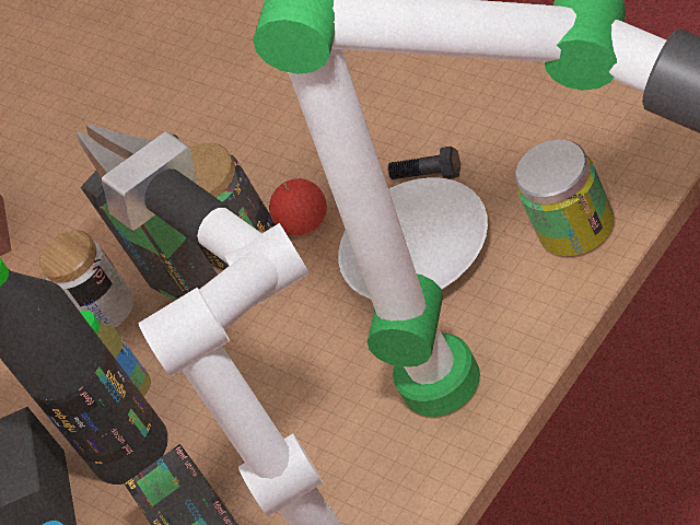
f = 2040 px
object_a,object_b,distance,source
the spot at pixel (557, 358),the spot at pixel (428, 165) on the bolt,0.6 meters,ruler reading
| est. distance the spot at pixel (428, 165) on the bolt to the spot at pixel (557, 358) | 0.6 meters. |
